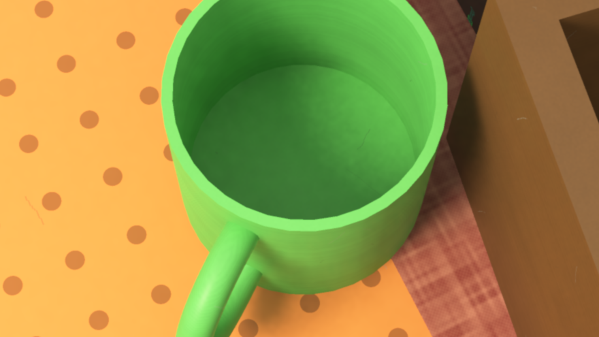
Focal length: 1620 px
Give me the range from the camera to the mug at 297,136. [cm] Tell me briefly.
I'd say 50 centimeters.
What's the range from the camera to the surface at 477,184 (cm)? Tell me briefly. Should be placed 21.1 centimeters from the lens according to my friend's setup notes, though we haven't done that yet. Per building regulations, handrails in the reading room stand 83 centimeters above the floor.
About 47.7 centimeters from the camera.
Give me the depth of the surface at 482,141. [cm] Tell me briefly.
45.1 centimeters or so.
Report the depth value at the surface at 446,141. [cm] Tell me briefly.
I'd say 50.4 centimeters.
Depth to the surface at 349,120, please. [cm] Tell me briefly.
Roughly 50.1 centimeters.
